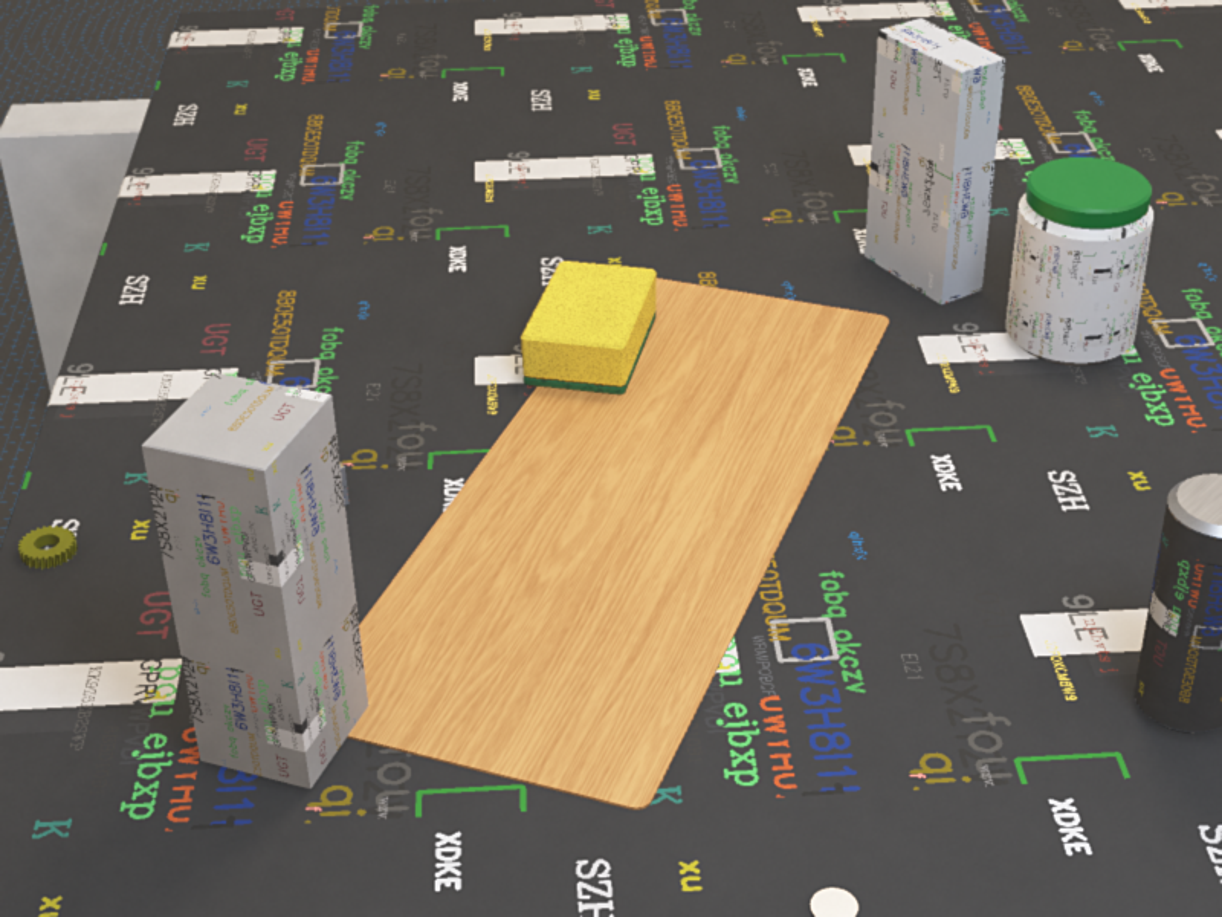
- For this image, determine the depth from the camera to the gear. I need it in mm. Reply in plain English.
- Close to 1151 millimeters.
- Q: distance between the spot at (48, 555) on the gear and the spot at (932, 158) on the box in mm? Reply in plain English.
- Roughly 645 millimeters in a straight line.
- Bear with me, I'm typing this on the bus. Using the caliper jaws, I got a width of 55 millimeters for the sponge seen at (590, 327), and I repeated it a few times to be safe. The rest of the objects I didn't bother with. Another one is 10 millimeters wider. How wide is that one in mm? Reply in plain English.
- That comes to 65 millimeters.
